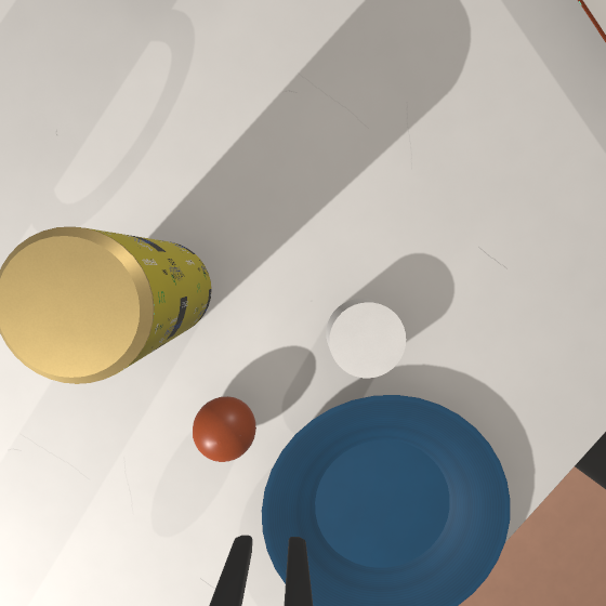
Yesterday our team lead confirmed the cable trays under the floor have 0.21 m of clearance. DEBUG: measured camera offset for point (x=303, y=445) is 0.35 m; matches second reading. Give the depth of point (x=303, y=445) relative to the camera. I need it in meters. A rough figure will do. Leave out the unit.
0.35

